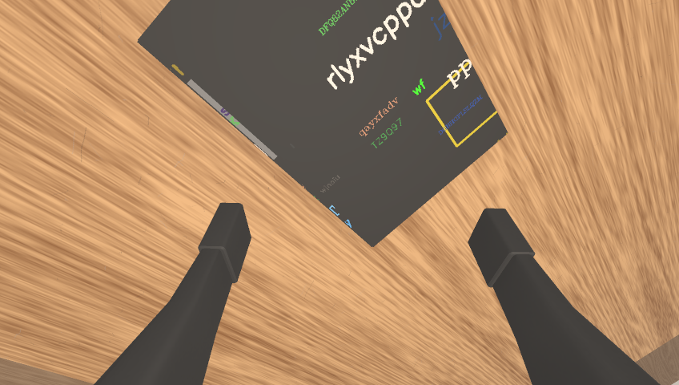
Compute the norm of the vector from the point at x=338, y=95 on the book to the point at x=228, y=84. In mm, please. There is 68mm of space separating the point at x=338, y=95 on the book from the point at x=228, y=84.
68mm
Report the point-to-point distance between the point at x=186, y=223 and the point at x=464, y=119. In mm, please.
Around 237mm
